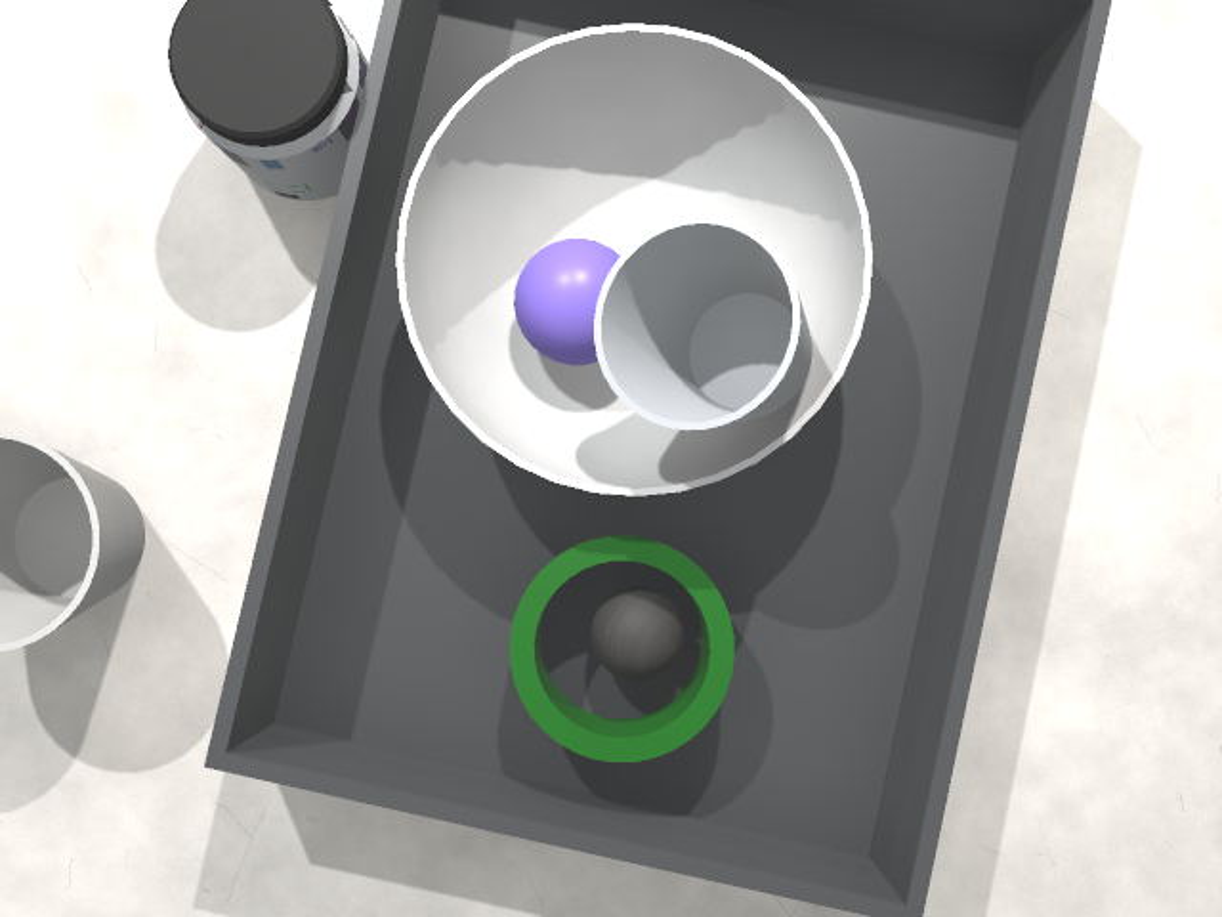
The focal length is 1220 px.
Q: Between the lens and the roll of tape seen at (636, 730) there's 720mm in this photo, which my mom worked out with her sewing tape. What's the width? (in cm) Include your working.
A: Distance = 72.0 cm (from the question)
Endpoints: (510, 648), (734, 648)
Span in pixels = 734 - 510 = 224 px
Real span = distance * span in pixels / focal length = 72.0 * 224 / 1220 = 13.2 cm
